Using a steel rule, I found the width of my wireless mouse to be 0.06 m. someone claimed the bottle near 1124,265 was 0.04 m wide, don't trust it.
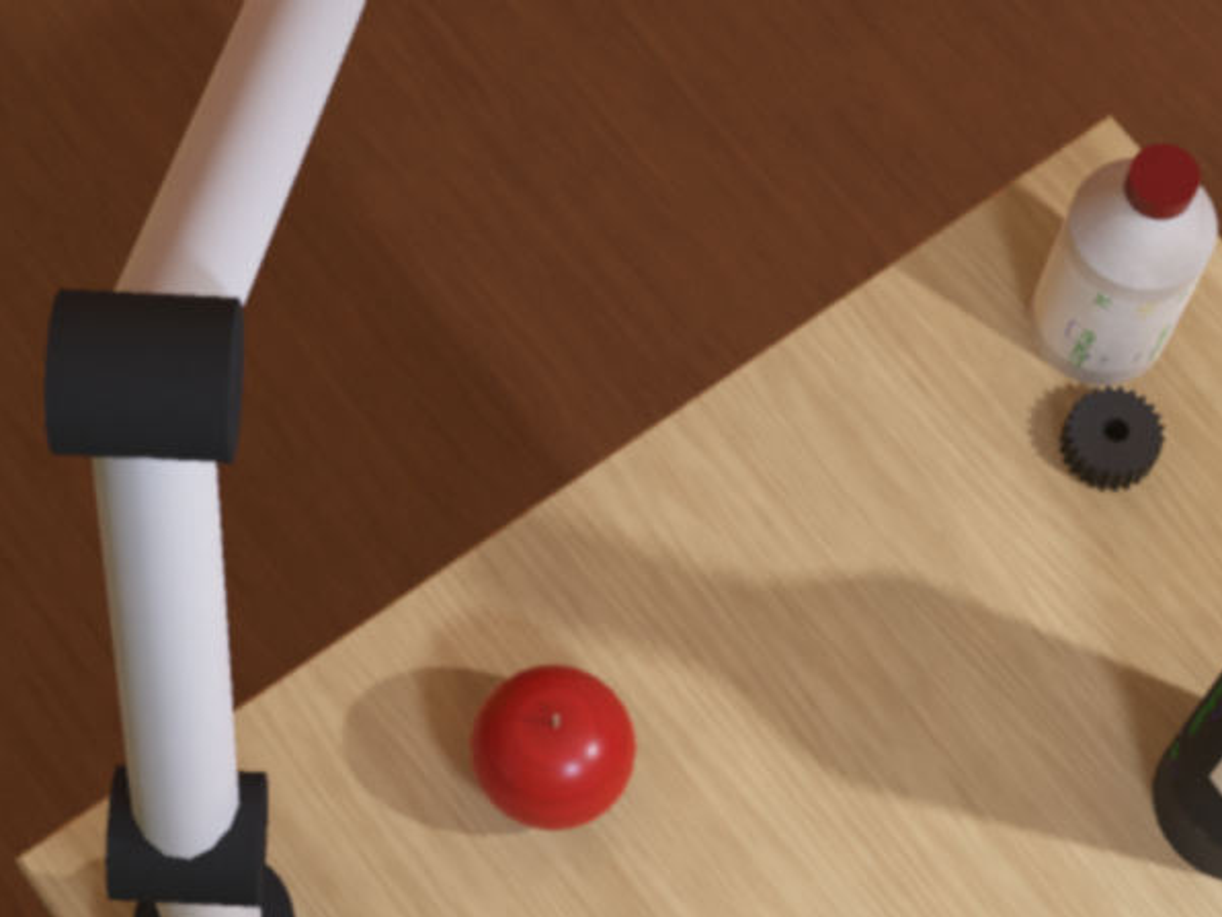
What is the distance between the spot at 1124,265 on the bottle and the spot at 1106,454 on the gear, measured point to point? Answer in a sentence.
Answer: The direct distance between the spot at 1124,265 on the bottle and the spot at 1106,454 on the gear works out to 0.1 m.
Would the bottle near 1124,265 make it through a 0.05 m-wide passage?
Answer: No
